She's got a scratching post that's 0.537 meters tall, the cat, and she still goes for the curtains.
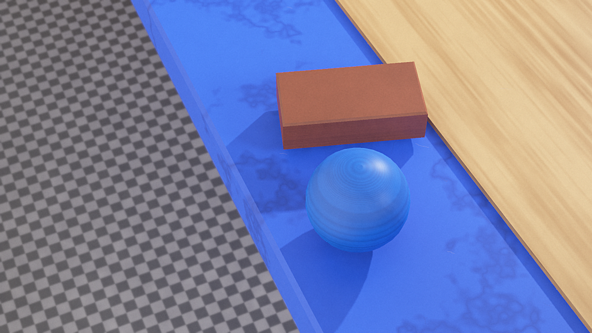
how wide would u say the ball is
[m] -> 0.039 meters
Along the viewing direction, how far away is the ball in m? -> 0.349 meters
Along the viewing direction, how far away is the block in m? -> 0.401 meters
